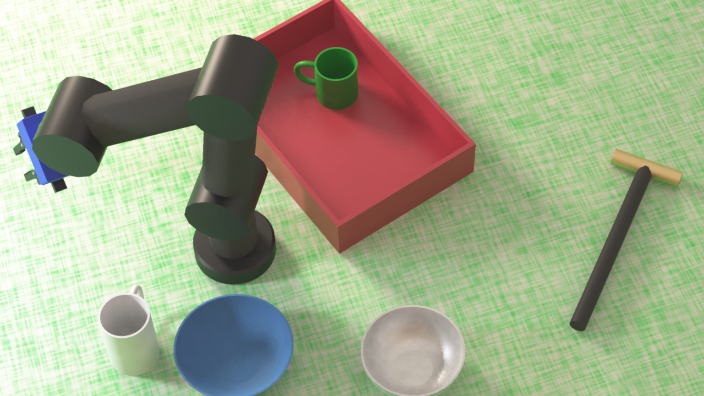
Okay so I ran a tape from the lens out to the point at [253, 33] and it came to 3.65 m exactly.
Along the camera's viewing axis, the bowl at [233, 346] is 3.19 m out.
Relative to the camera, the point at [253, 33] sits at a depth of 3.65 m.
